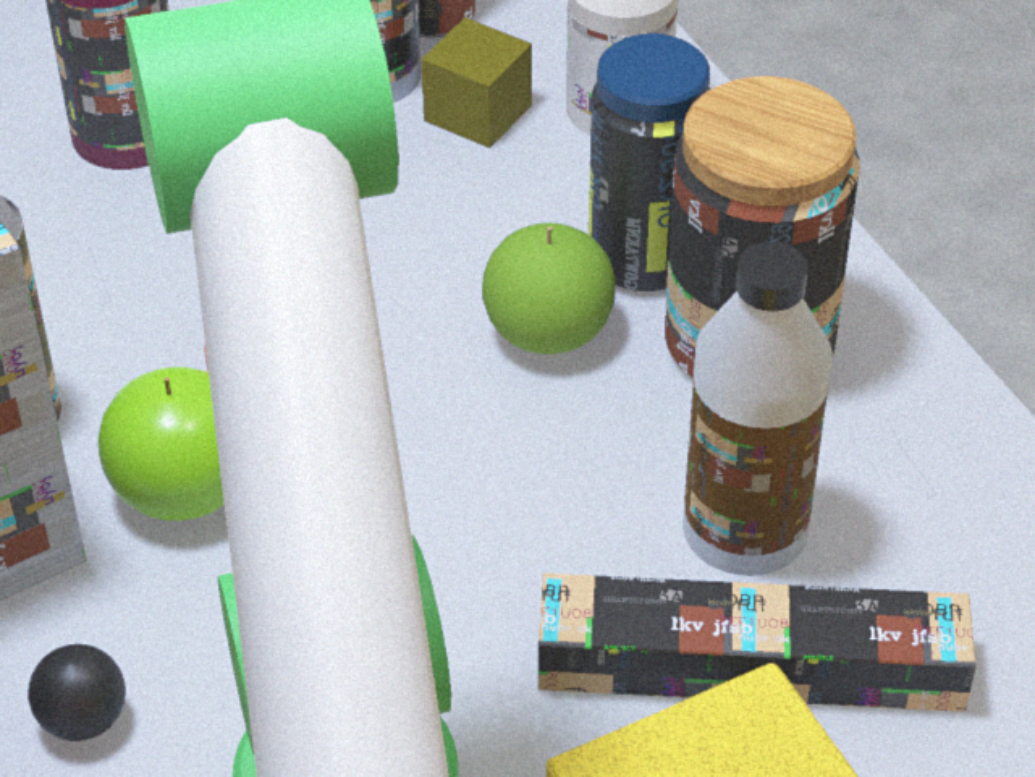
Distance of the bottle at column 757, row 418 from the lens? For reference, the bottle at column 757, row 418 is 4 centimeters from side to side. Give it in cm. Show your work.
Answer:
Actual size: about 4.0 cm, as given
Edge pixels: (691, 403), (823, 414)
Size in the image = sqrt((823 - 691)^2 + (414 - 403)^2) = 132 px
Focal length: about 2330 px
Distance = focal length * actual size / size in the image = 2330 * 4.0 / 132 = 70.6 cm
